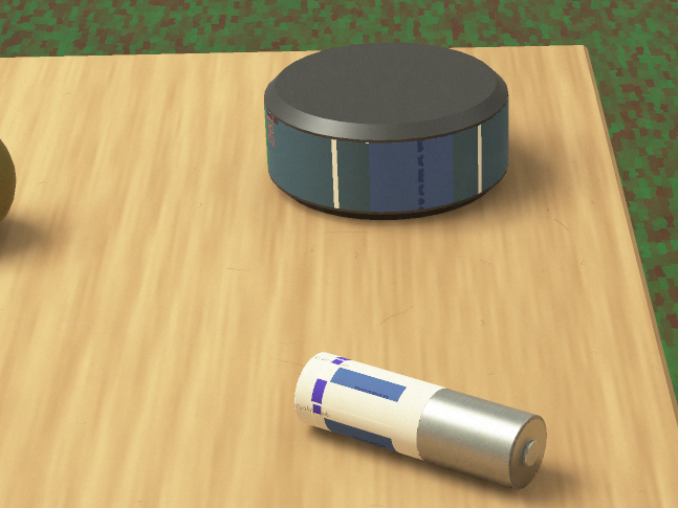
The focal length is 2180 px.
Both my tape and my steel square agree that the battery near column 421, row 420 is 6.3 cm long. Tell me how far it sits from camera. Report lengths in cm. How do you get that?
Actual size = 6.3 cm (your figure)
Edges: (297, 381), (542, 456)
Size in the image = √((542 - 297)² + (456 - 381)²) = 256 px
Depth = focal length · actual size / size in the image = 2180 · 6.3 / 256 = 53.6 cm
